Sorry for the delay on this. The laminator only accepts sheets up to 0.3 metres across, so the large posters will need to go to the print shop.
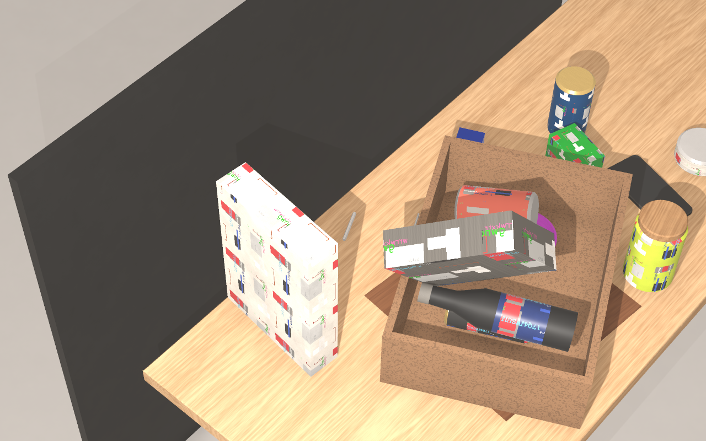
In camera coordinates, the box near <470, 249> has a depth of 1.9 metres.
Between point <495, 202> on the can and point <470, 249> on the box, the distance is 0.3 metres.
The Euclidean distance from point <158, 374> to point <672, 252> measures 0.8 metres.
